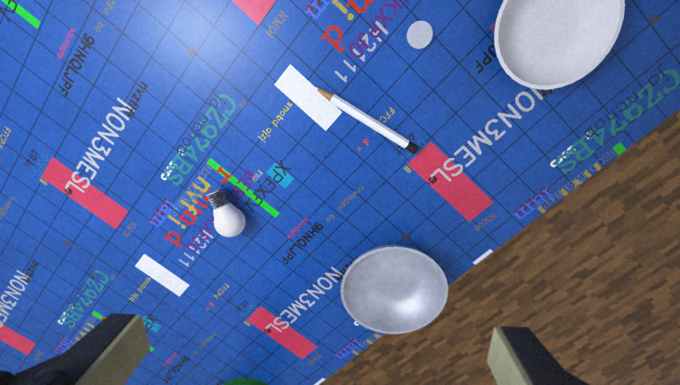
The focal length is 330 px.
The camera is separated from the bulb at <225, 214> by 13 inches.
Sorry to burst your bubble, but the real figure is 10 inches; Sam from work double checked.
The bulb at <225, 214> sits 10 inches from the camera.
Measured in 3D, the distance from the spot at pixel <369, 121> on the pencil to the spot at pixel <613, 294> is 50 inches.
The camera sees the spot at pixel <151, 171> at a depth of 10 inches.
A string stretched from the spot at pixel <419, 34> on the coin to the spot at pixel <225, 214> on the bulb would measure 8 inches.
